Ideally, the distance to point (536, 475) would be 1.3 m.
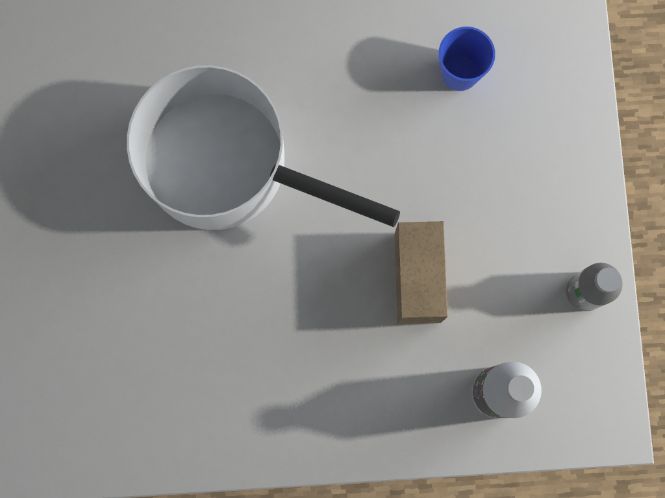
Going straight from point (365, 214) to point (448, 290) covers 0.19 m.
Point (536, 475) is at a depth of 2.32 m.
